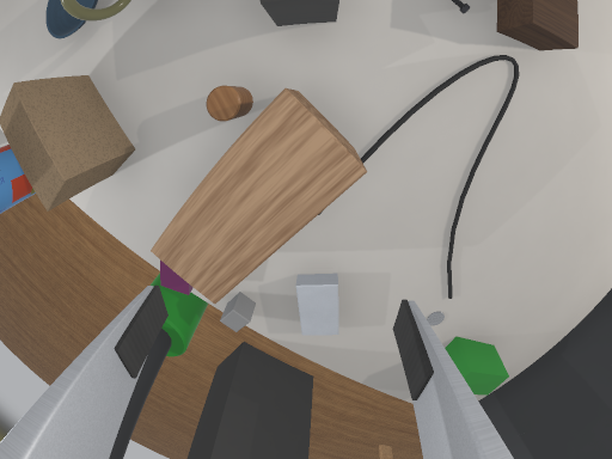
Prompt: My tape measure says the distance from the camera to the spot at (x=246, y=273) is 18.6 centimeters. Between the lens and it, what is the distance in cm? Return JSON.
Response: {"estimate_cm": 18.6}

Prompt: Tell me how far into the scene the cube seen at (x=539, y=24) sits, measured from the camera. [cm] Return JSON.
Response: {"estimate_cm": 11.4}

